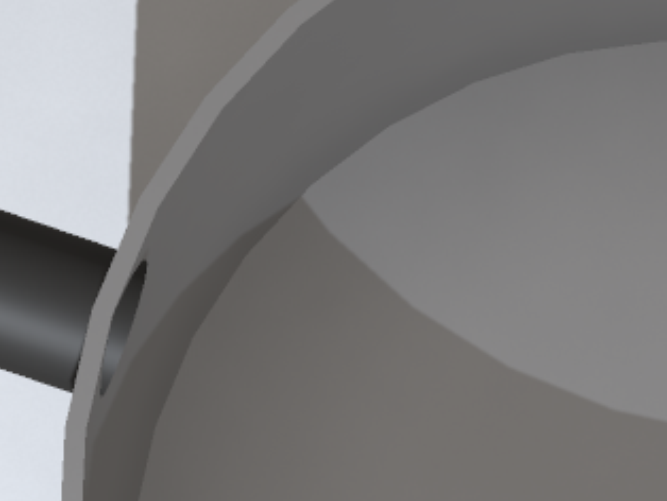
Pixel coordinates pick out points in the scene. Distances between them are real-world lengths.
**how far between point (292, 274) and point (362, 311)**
~13 mm.

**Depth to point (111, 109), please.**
~762 mm.

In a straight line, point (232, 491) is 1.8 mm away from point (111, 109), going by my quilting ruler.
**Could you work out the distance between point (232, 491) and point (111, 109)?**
It looks closer to 69 mm, so I'd double-check that 1.8 mm.

